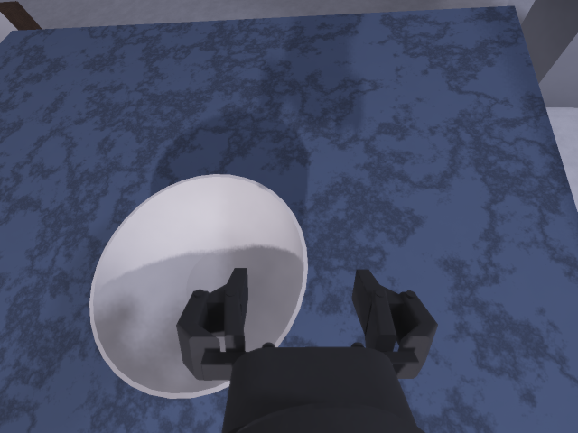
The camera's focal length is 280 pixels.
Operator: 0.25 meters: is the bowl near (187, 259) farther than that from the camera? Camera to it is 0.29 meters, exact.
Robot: Yes.
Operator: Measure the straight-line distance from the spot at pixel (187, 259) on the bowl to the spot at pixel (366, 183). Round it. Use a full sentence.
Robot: The 3D distance between the spot at pixel (187, 259) on the bowl and the spot at pixel (366, 183) comes to 0.21 meters.
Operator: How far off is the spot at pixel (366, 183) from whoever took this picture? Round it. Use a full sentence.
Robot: Relative to the camera, the spot at pixel (366, 183) sits at a depth of 0.31 meters.
